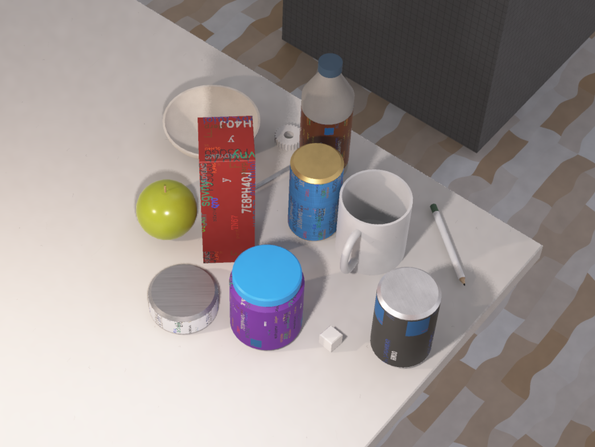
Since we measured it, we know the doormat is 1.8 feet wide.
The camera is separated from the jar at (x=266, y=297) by 4.9 feet.
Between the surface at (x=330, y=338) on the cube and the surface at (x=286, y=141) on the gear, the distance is 1.1 feet.
